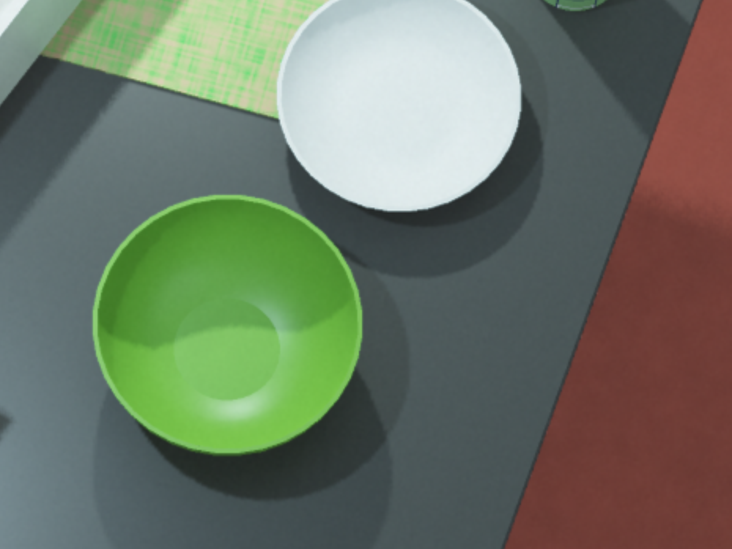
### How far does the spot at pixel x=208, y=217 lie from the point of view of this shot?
3 meters

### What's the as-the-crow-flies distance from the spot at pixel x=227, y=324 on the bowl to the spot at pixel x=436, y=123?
0.2 meters

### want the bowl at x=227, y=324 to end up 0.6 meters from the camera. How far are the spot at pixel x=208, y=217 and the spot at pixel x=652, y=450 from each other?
1.1 meters

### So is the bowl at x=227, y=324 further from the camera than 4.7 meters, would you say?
No

